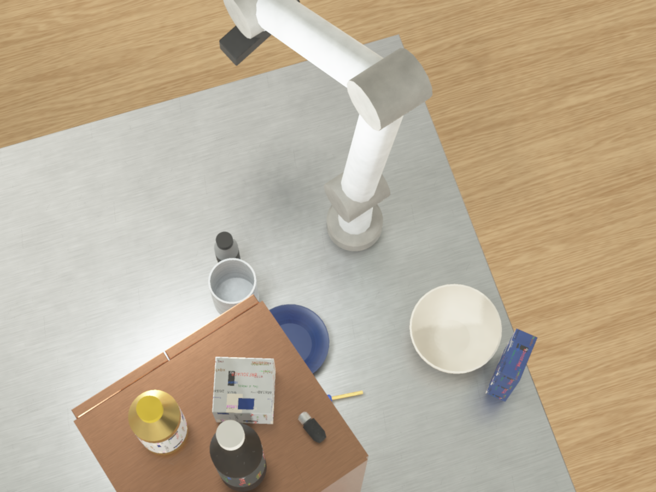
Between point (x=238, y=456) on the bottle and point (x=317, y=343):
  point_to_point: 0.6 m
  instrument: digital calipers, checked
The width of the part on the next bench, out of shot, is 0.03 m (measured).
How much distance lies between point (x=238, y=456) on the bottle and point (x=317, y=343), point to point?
0.6 m
